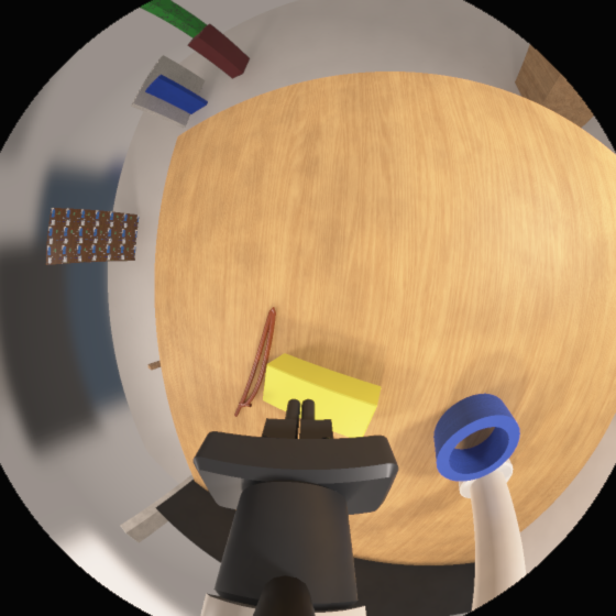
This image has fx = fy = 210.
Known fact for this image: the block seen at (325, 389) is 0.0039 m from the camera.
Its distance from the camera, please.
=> Roughly 0.211 m. The 0.0039 m figure must have the wrong number or unit.
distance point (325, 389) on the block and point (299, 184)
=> 0.243 m
